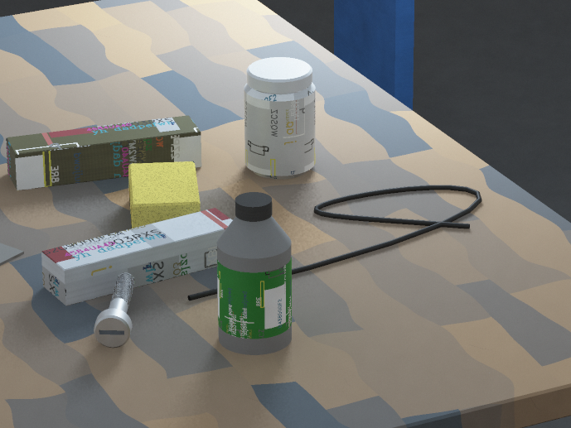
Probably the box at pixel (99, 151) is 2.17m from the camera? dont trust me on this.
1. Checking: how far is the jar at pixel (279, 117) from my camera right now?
2.43m
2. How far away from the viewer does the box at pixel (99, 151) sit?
2.45m
